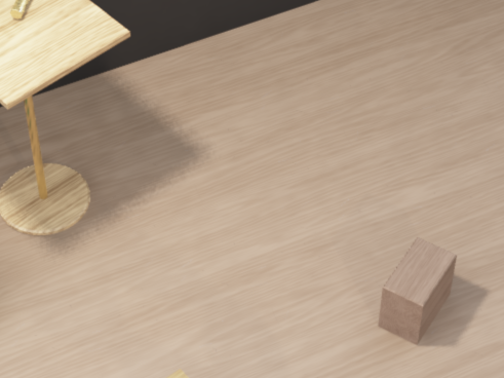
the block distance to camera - 1.36 metres
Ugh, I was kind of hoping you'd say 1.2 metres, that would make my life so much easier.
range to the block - 1.36 metres
